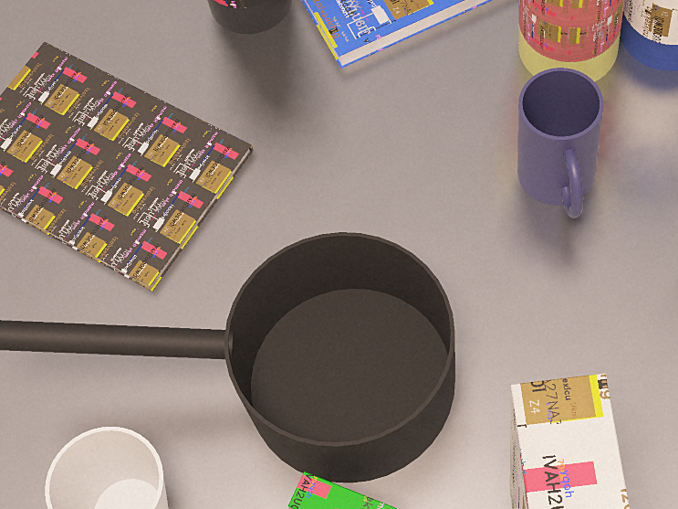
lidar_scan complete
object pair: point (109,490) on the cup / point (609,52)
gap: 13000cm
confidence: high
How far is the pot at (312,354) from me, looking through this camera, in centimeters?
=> About 116.9cm
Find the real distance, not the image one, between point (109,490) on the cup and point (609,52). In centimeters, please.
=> About 54.7cm, going by the photo. Is 13000cm a typo?
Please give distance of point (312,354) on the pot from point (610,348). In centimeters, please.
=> About 23.7cm
